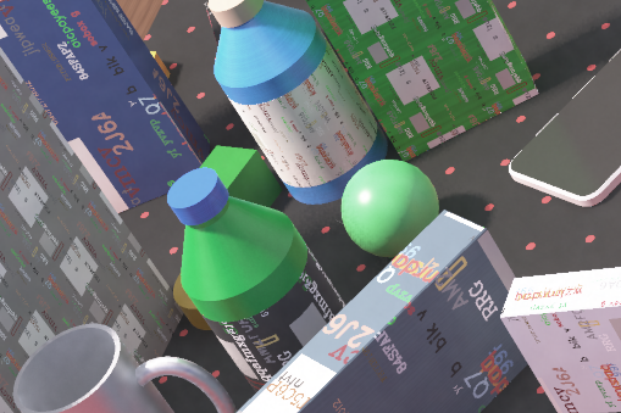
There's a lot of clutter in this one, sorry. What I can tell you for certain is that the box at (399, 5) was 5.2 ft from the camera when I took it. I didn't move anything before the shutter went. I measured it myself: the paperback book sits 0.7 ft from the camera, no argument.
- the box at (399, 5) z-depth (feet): 5.2
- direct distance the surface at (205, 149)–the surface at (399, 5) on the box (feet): 0.7
